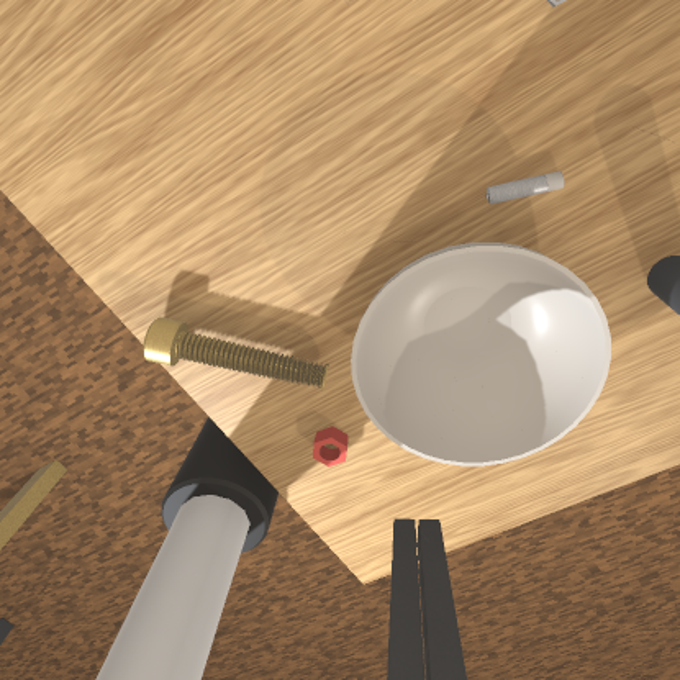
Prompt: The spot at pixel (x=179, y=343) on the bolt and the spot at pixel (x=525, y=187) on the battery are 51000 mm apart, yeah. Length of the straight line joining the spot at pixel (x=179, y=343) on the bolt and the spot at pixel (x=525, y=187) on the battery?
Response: About 245 mm, going by the photo. Is 51000 mm a typo?

